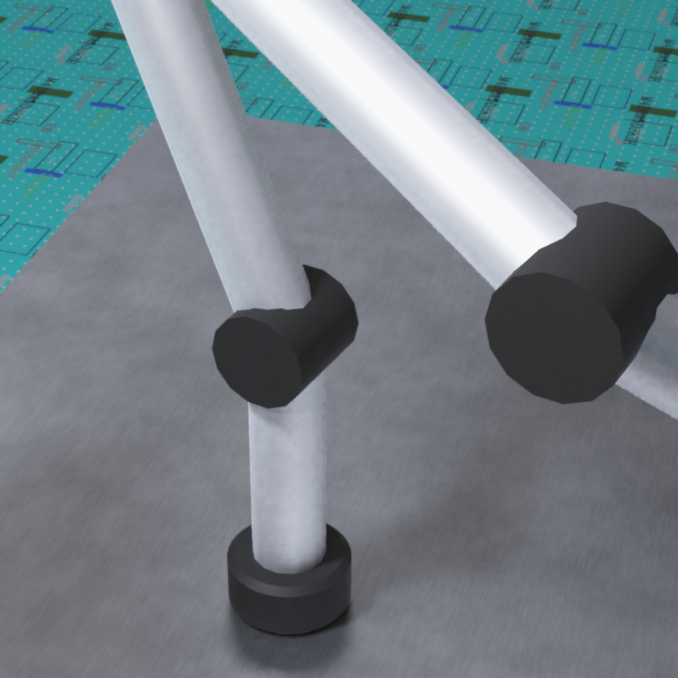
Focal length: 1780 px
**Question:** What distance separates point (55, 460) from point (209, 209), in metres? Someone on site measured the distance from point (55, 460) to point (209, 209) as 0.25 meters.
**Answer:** 0.25 meters

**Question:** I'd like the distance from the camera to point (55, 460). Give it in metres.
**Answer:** roughly 0.91 meters

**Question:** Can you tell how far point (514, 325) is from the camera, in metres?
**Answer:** roughly 0.515 meters

